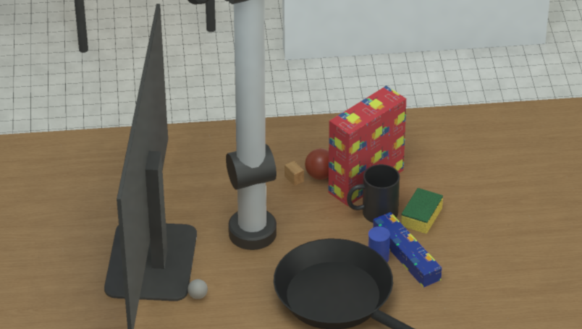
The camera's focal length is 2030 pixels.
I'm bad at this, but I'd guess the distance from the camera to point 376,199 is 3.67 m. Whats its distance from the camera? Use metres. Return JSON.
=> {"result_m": 4.19}
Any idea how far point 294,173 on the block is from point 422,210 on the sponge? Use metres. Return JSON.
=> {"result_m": 0.29}
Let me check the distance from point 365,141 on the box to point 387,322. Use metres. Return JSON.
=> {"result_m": 0.43}
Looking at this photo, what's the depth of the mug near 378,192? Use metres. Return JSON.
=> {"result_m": 4.17}
